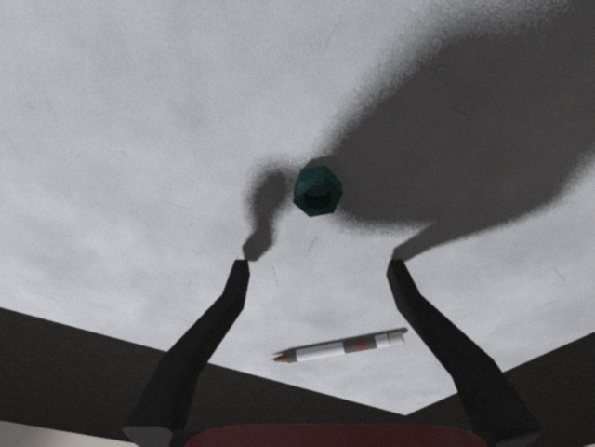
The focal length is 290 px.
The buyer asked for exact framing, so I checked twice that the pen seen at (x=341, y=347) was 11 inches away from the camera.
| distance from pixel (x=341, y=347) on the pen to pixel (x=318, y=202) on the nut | 7 inches |
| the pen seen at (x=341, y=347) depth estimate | 11 inches |
